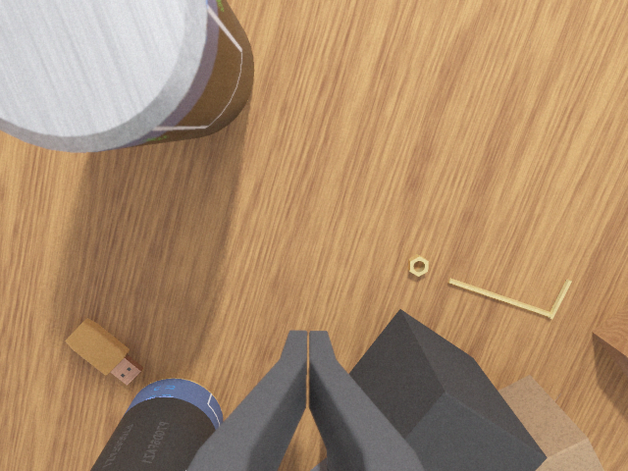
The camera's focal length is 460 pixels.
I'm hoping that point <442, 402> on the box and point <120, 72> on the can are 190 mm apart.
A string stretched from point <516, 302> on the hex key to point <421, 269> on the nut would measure 57 mm.
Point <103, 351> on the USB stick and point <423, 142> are 200 mm apart.
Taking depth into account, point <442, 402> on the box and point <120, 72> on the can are 153 mm apart.
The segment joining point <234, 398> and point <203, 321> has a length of 50 mm.
